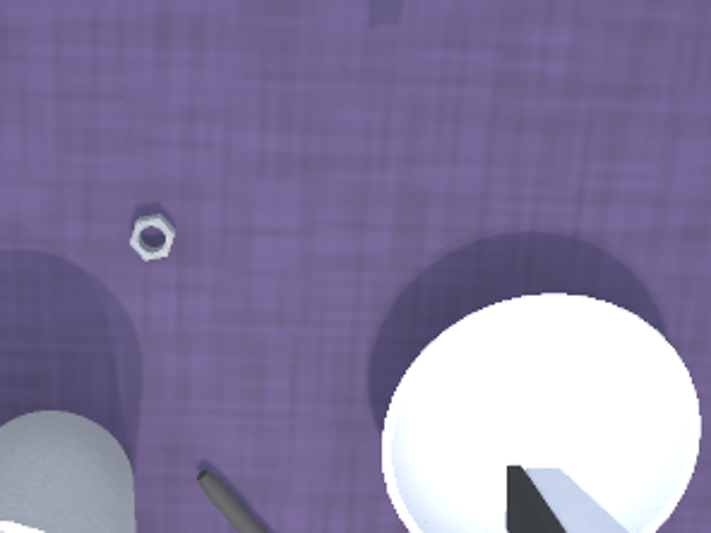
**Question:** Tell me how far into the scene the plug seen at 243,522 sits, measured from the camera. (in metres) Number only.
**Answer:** 0.294

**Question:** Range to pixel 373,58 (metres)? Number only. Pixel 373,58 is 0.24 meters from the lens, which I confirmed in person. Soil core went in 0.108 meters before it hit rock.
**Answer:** 0.24

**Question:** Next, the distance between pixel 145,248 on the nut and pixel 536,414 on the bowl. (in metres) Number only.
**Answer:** 0.132

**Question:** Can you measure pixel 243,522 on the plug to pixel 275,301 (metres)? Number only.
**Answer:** 0.073

